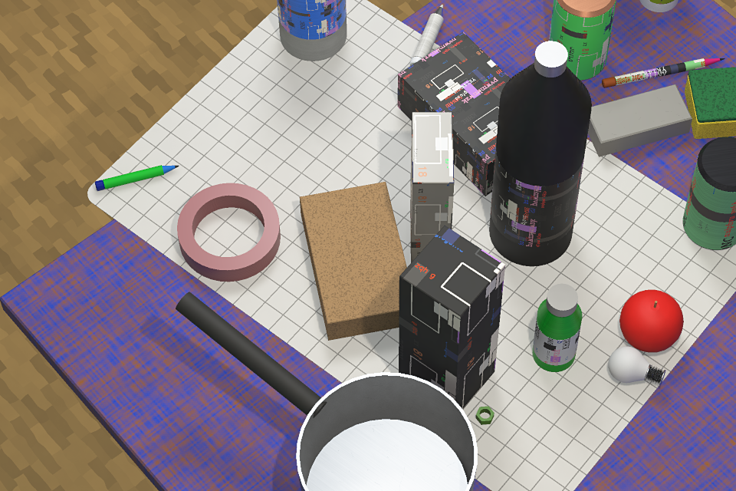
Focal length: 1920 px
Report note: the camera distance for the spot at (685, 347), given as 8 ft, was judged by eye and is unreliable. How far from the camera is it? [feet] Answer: 6 ft
